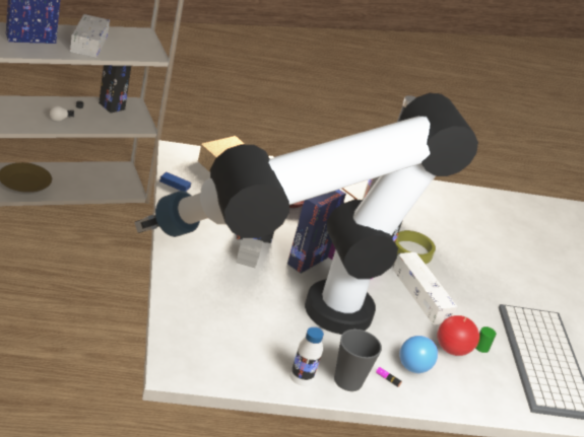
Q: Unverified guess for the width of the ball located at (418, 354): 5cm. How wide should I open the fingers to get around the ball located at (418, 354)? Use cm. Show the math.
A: Distance ≈ 193.3 cm
Edge pixels: (399, 354), (437, 354)
Size in the image = 437 - 399 = 38 px
Focal length ≈ 1050 px
Physical size = distance * size in the image / focal length = 193.3 * 38 / 1050 = 7.0 cm
